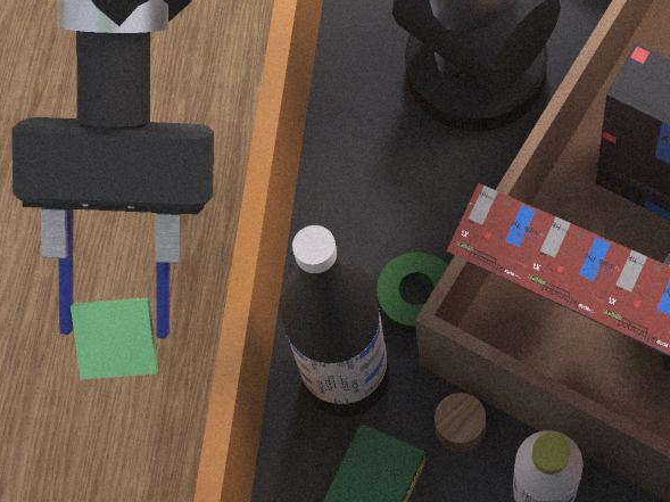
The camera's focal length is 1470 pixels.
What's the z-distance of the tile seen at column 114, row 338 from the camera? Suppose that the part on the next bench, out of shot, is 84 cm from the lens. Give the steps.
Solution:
Real size ≈ 6.1 cm
Opposite edges: (75, 341), (153, 335)
Apparent size = sqrt((153 - 75)^2 + (341 - 335)^2) = 78 px
Distance from the camera = focal length * real size / apparent size = 1470 * 6.1 / 78 = 115.0 cm
